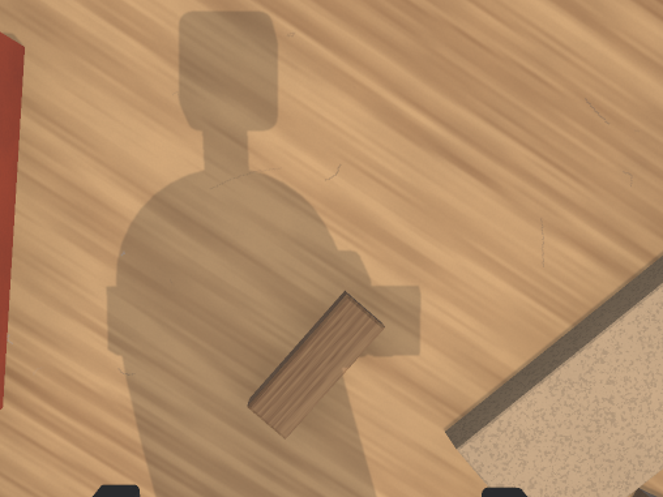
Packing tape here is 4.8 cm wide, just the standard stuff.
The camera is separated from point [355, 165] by 29.2 cm.
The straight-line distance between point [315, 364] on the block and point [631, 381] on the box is 12.9 cm.
